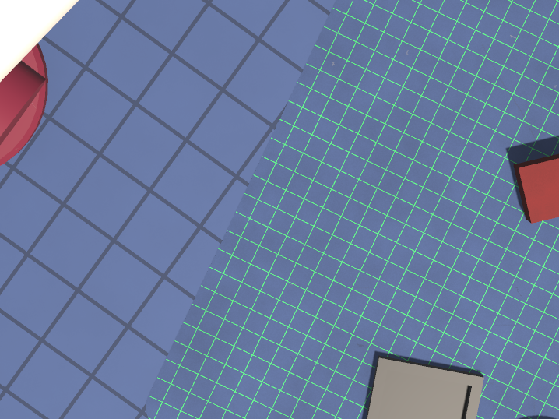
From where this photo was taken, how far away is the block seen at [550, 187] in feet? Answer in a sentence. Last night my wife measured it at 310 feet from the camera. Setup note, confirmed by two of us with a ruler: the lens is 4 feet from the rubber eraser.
310 feet can't be right. It looks like about 6.7 feet.
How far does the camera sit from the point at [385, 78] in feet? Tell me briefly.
6.8 feet or so.
